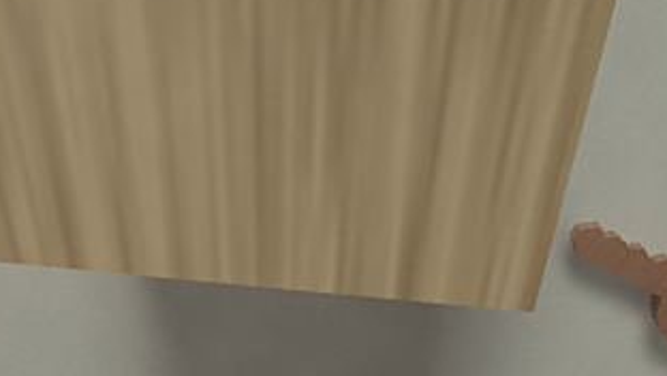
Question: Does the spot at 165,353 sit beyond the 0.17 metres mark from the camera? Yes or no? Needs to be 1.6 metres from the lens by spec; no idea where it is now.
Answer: no

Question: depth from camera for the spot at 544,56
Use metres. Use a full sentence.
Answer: Seen from the camera, the spot at 544,56 lies at a depth of 0.04 metres.

